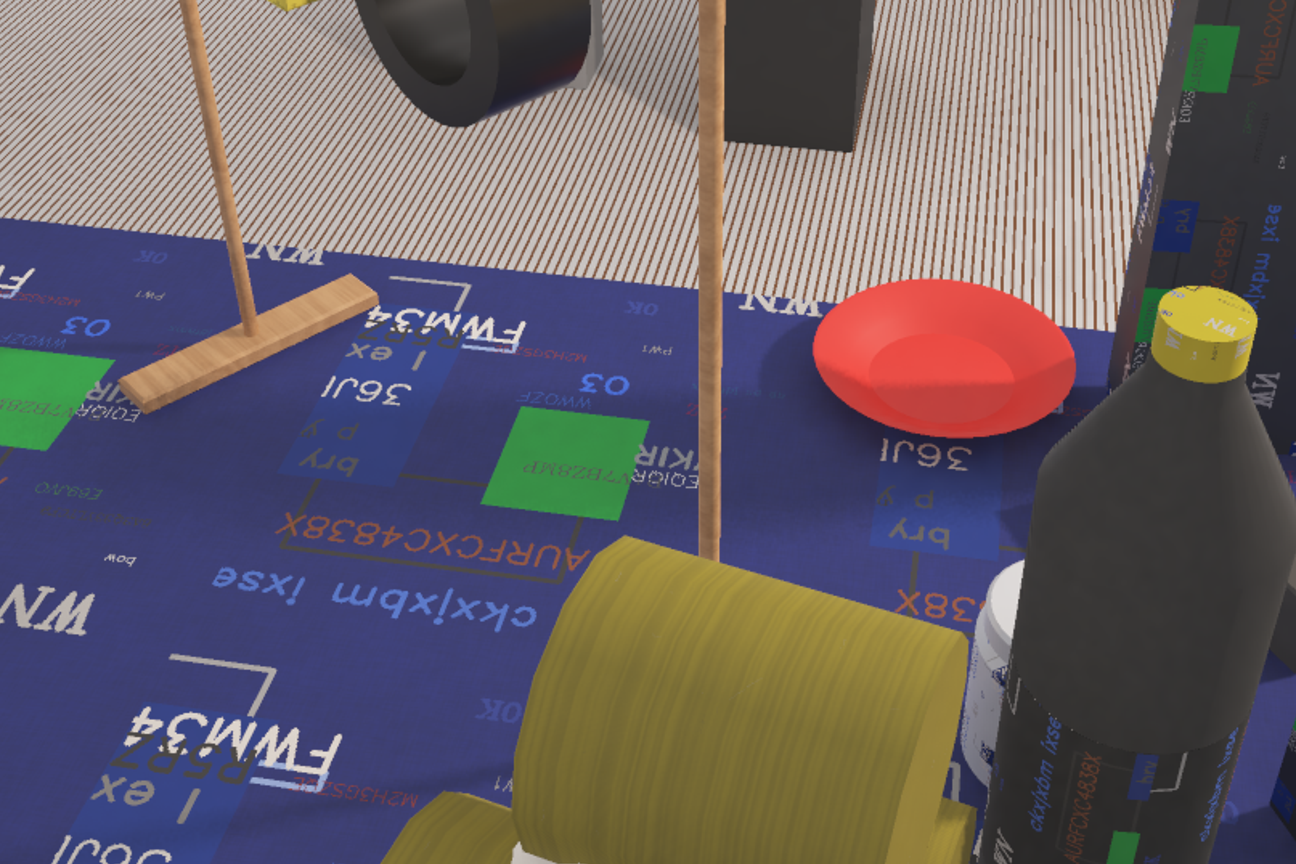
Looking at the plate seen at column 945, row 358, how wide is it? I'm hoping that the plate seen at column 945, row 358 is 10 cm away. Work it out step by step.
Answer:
Distance from the camera ≈ 98.1 cm
Endpoints: (815, 348), (1074, 368)
Size in the image = √((1074 − 815)² + (368 − 348)²) = 260 px
Focal length ≈ 1670 px
Actual size = distance from the camera × size in the image / focal length = 98.1 × 260 / 1670 = 15.3 cm
